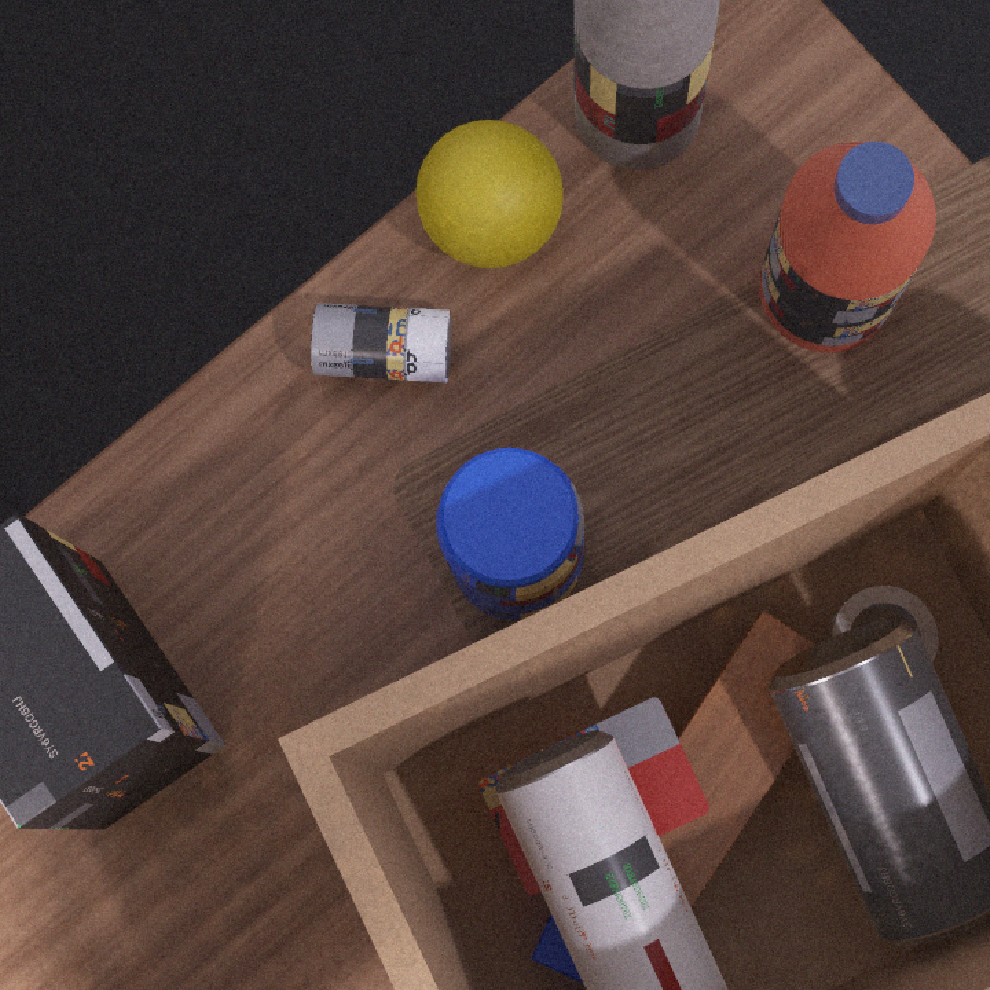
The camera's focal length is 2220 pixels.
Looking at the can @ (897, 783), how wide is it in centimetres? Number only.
6.4
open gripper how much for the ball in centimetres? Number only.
6.4
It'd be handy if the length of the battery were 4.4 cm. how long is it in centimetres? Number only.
6.2
